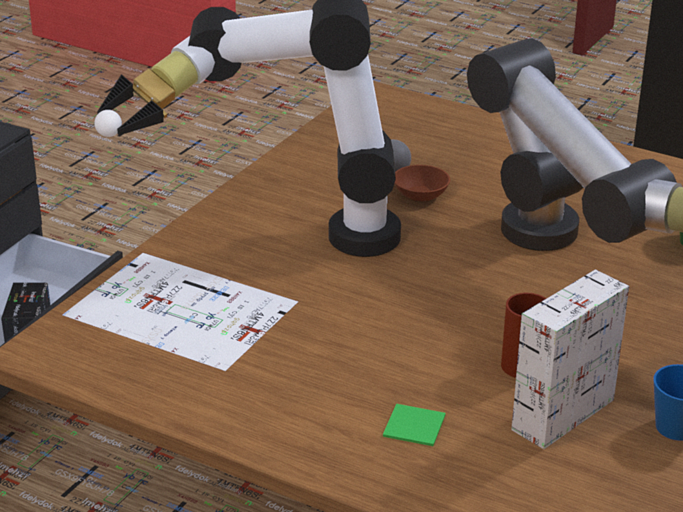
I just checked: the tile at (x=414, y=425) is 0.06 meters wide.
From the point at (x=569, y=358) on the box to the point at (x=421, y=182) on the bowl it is 0.64 meters.
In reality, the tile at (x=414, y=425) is 0.06 meters wide.
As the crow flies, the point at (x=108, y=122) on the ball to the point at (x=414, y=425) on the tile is 0.61 meters.
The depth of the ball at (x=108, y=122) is 1.9 meters.
